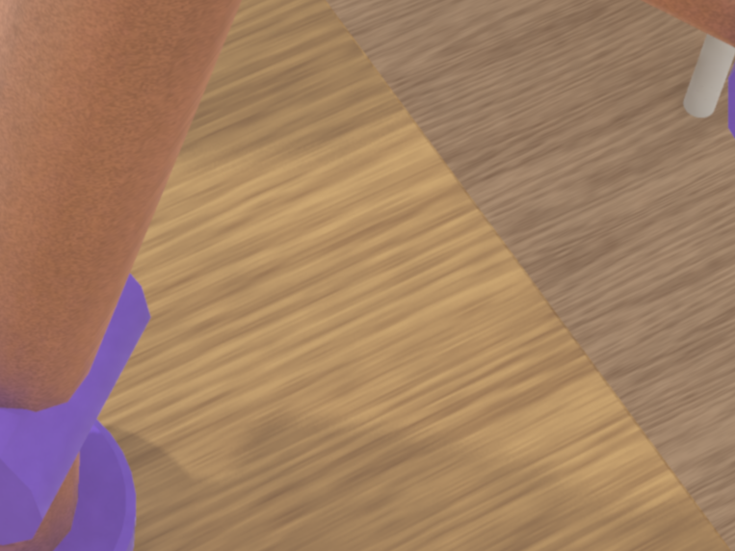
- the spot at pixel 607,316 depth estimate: 218 cm
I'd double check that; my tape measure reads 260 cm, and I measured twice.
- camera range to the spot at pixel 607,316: 260 cm
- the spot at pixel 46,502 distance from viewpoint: 108 cm
